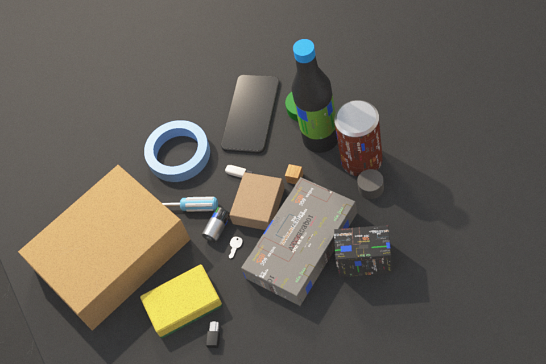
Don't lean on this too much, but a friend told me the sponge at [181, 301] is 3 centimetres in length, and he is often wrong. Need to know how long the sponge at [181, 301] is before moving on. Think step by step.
Distance from the camera ≈ 131.0 cm
Edge pixels: (149, 318), (212, 285)
Size in the image = √((212 − 149)² + (318 − 285)²) = 71 px
Focal length ≈ 890 px
Real size = distance from the camera × size in the image / focal length = 131.0 × 71 / 890 = 10.5 cm
